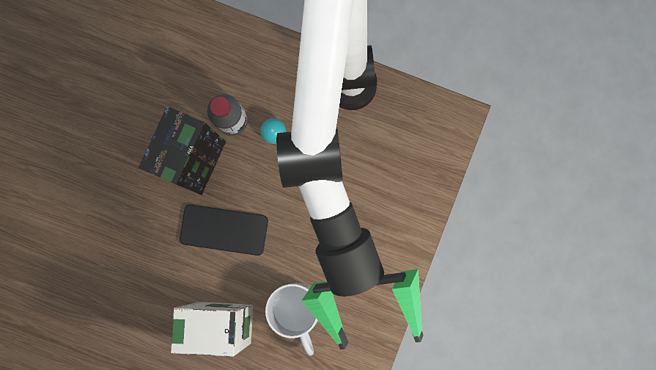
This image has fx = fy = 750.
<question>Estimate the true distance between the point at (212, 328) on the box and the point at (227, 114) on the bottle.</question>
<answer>0.336 m</answer>
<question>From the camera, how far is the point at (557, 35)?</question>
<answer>2.063 m</answer>
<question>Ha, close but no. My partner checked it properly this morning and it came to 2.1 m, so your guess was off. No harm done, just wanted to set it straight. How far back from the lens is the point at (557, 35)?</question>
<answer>2.1 m</answer>
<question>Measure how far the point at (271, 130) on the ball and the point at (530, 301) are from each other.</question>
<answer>1.082 m</answer>
